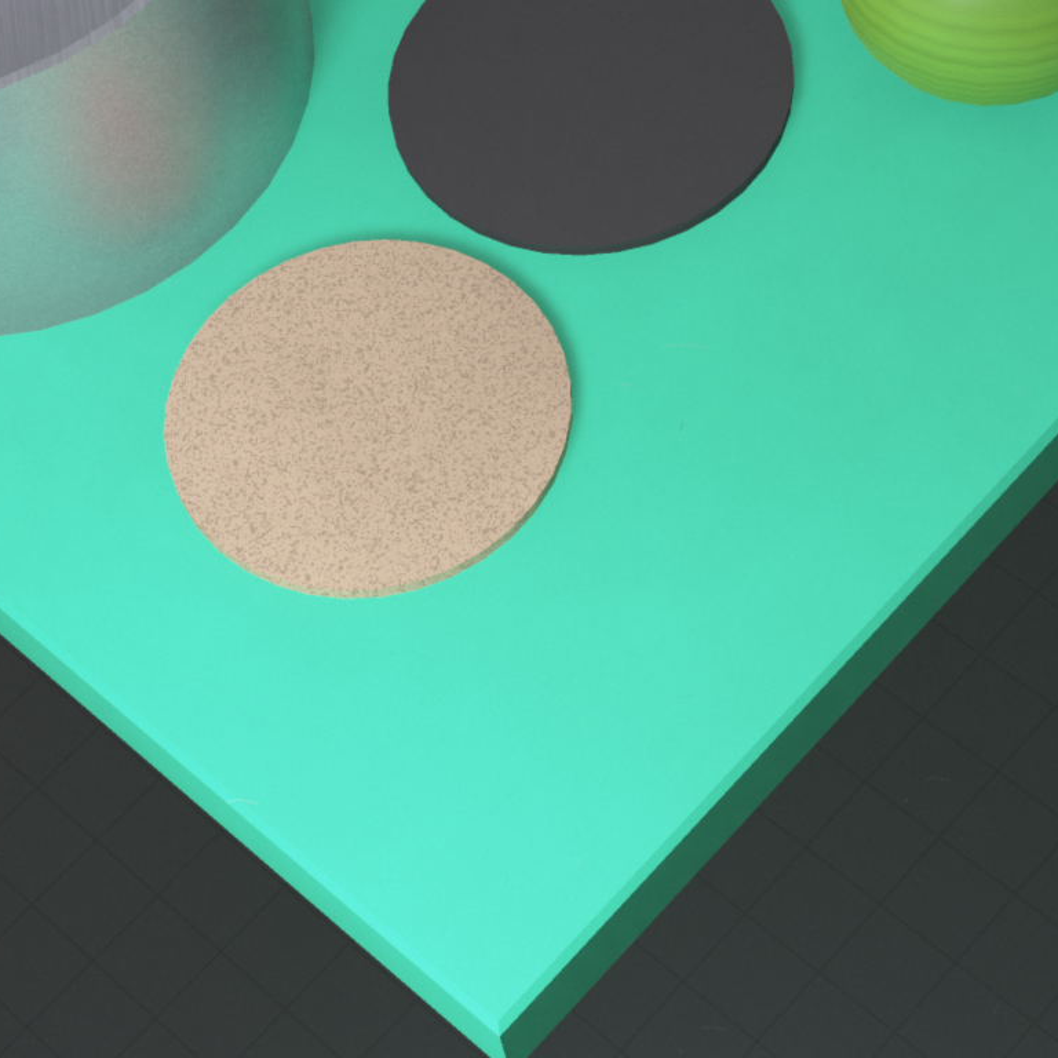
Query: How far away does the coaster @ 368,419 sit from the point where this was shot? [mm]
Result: ~673 mm
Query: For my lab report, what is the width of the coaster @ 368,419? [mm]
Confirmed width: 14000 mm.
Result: Roughly 100 mm. The 14000 mm figure must have the wrong number or unit.
